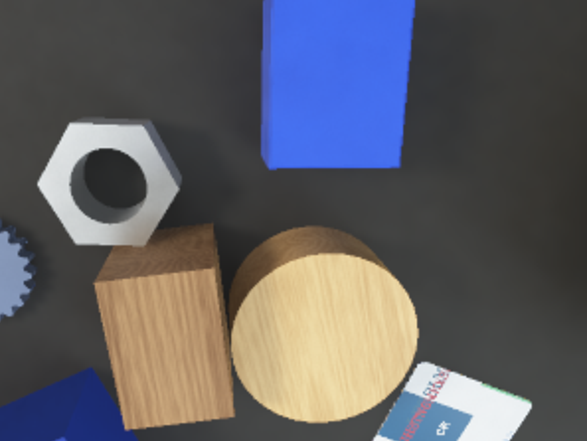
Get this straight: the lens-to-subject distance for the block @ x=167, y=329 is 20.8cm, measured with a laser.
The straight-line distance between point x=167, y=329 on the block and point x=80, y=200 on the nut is 7.1cm.
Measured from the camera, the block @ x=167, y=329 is 20.8cm away.
